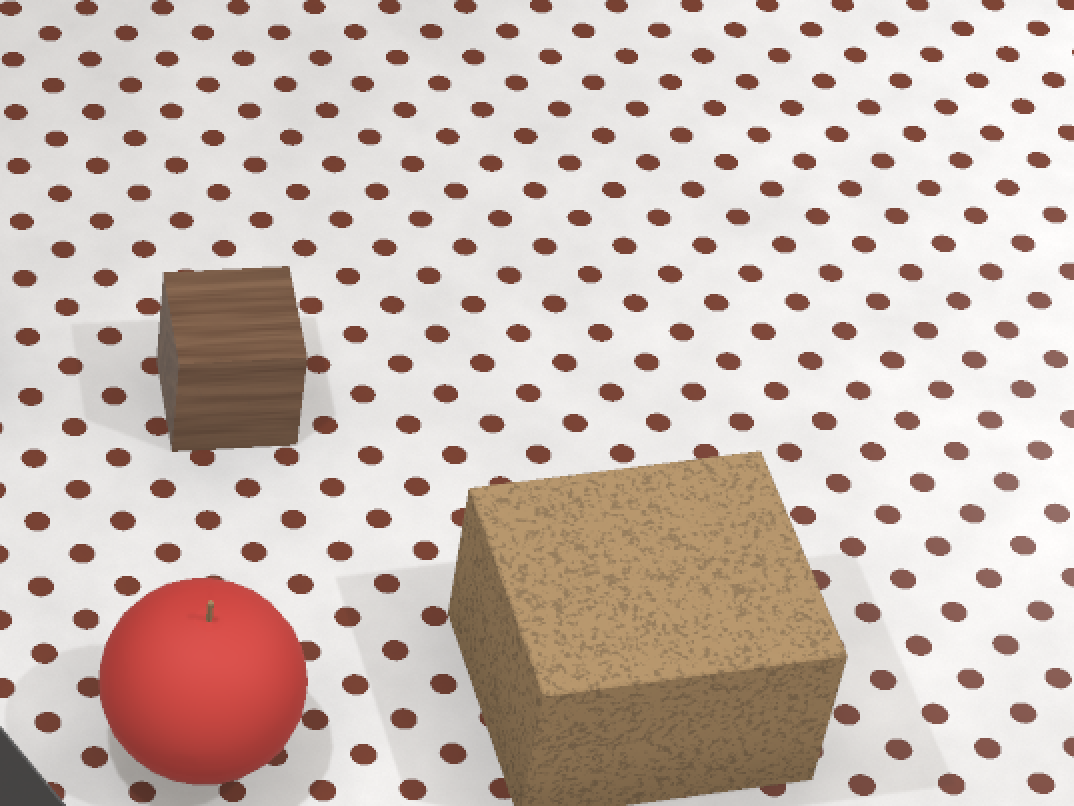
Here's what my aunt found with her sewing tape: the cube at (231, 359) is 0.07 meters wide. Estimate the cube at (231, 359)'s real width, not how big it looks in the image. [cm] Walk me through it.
True span ≈ 7.0 cm (as stated)
So the width is 7.0 cm.
